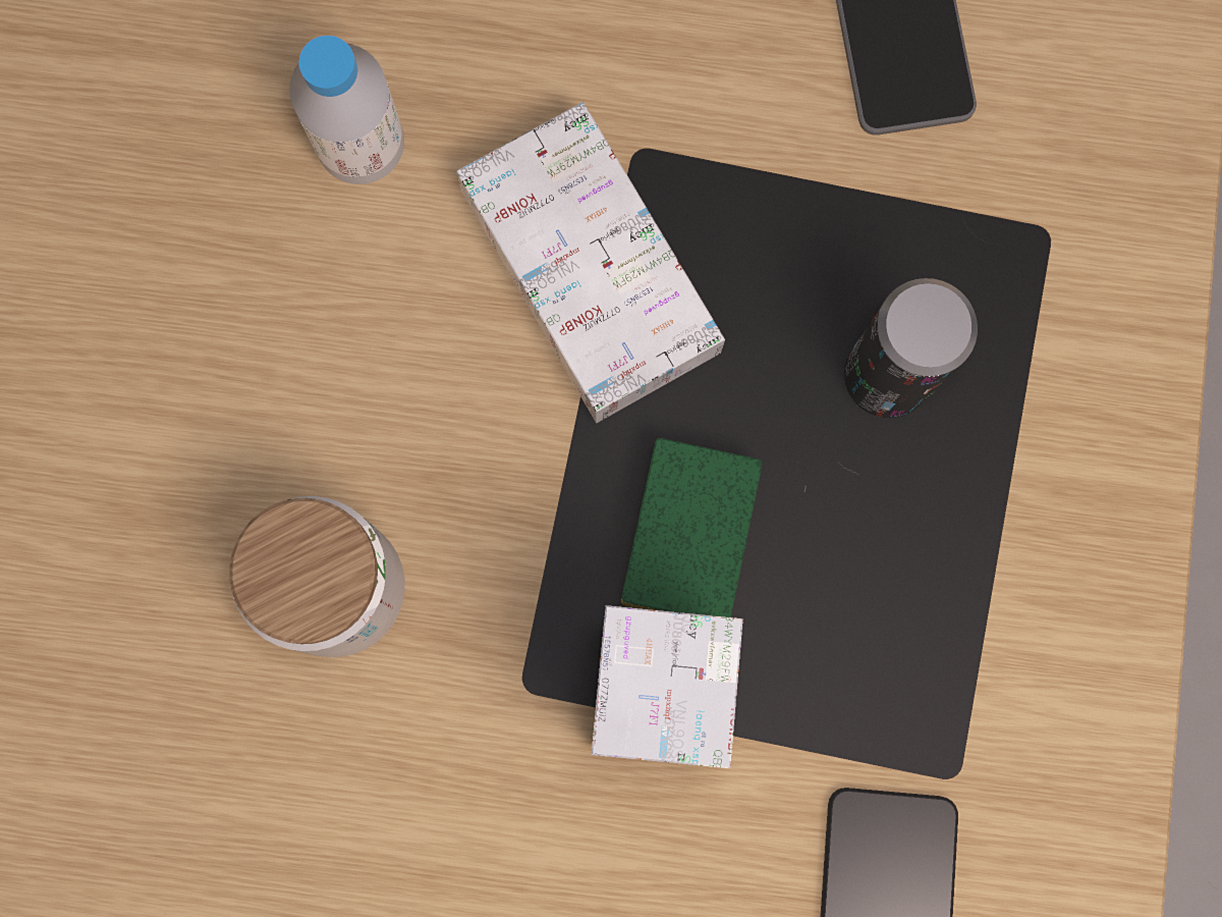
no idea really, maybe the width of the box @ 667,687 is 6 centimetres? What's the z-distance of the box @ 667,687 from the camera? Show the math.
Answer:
Physical size ≈ 6.5 cm
Opposite edges: (599, 680), (736, 693)
Apparent size = √((736 − 599)² + (693 − 680)²) = 138 px
Focal length ≈ 1710 px
Distance = focal length × physical size / apparent size = 1710 × 6.5 / 138 = 80.5 cm
